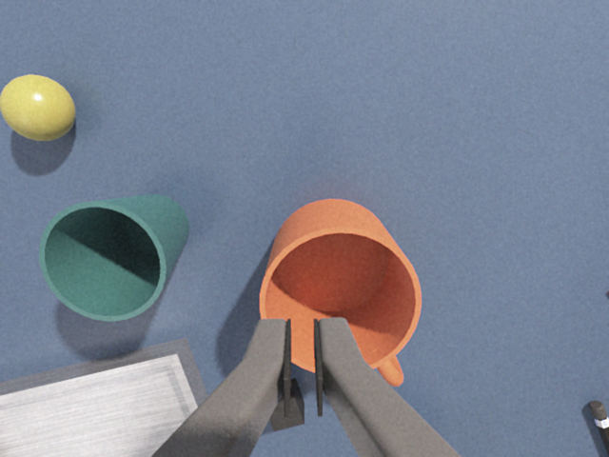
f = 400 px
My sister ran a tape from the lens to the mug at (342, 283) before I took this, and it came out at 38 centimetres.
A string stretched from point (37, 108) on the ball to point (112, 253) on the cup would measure 12.5 centimetres.
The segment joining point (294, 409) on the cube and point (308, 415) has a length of 4.7 centimetres.
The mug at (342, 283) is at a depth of 38 centimetres.
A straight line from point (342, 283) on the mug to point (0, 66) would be 34.9 centimetres long.
